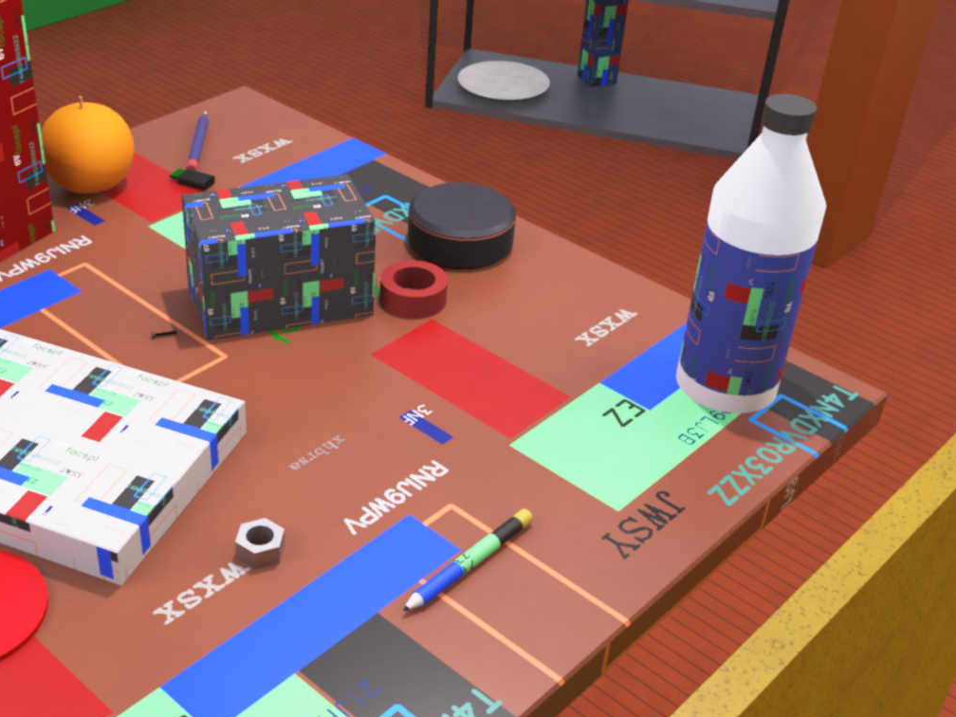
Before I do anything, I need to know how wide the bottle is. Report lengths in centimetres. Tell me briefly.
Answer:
6.7 cm or so.
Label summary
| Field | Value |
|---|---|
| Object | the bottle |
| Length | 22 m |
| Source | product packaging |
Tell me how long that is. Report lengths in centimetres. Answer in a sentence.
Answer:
It looks closer to 21.5 cm, so I'd double-check that 22 m.
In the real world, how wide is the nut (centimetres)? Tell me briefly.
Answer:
Roughly 2.8 cm.
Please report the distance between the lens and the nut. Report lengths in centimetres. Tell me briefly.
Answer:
About 76.7 cm.
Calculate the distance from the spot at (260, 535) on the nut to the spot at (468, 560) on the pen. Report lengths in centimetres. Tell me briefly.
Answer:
~12.4 cm
